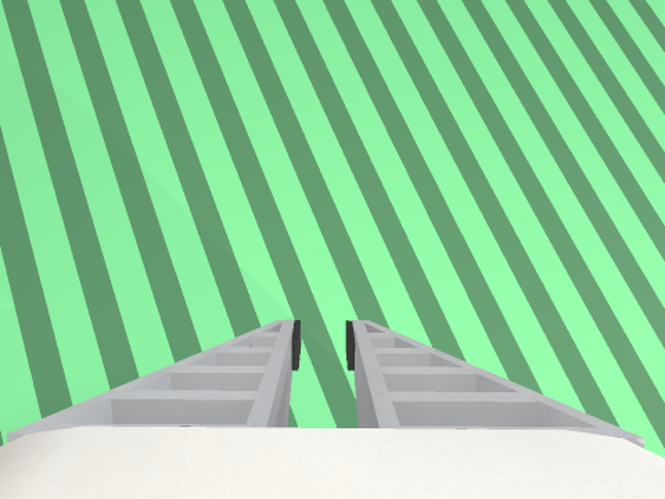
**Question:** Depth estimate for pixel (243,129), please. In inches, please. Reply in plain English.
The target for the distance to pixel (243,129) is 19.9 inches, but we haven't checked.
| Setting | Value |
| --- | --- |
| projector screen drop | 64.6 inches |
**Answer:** Close to 14 inches.

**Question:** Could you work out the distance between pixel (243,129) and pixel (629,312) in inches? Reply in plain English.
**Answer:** 11 inches or so.

